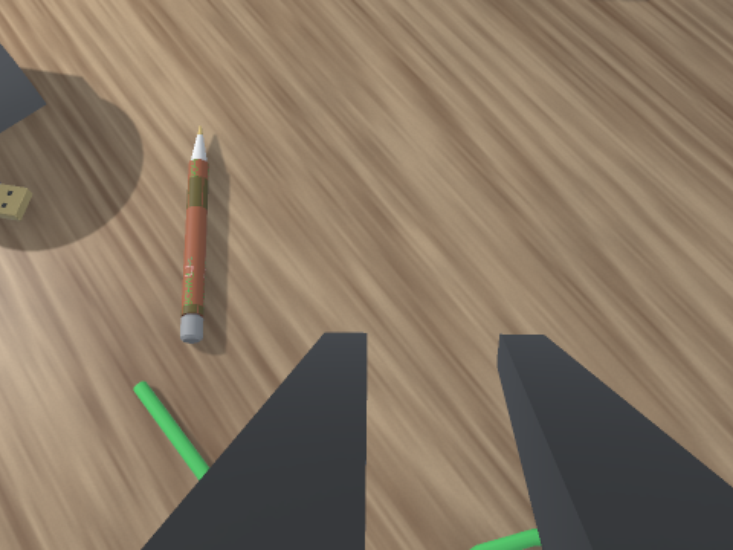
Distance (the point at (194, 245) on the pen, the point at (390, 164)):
3in
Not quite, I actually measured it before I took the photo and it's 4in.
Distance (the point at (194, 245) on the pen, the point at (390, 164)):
4in
